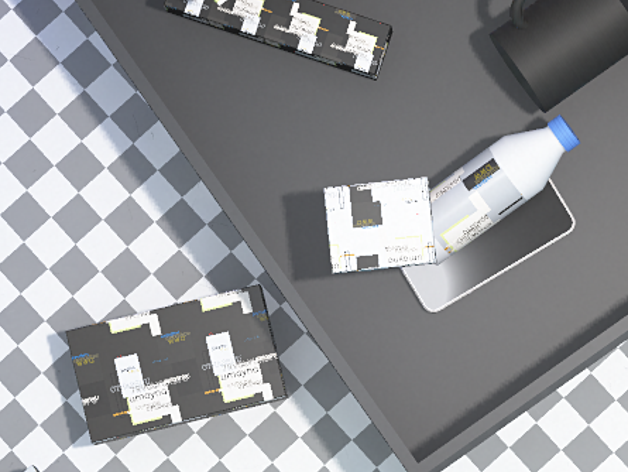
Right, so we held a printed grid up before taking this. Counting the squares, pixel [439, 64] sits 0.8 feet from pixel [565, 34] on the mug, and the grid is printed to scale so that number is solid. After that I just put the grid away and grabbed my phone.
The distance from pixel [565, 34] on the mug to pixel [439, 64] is 0.8 feet.
